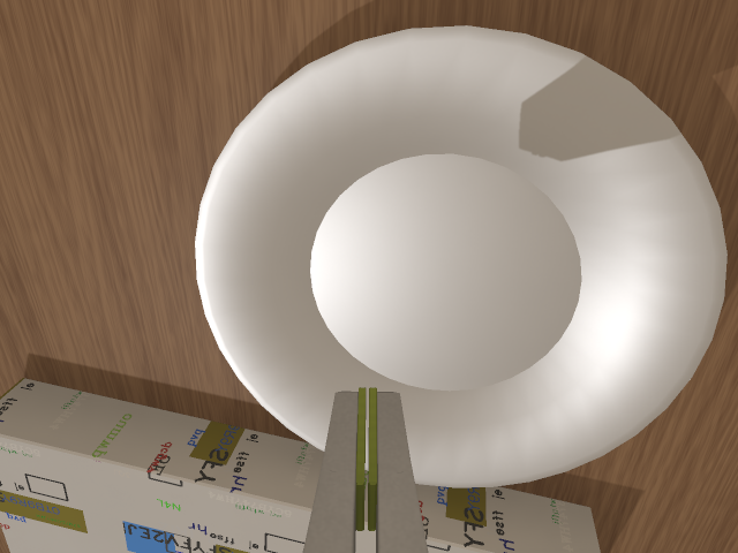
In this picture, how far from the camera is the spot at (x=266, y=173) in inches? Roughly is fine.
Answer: 6
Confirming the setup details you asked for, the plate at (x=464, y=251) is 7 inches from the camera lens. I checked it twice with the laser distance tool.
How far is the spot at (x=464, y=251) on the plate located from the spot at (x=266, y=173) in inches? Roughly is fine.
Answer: 3
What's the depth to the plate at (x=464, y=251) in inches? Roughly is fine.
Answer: 7
